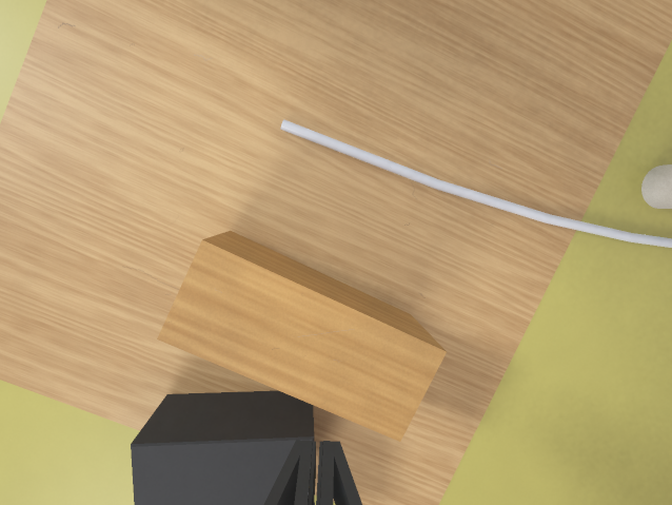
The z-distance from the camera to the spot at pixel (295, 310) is 160 mm.
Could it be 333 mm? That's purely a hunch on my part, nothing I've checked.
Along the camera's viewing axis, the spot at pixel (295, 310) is 160 mm out.
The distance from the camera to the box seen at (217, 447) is 175 mm.
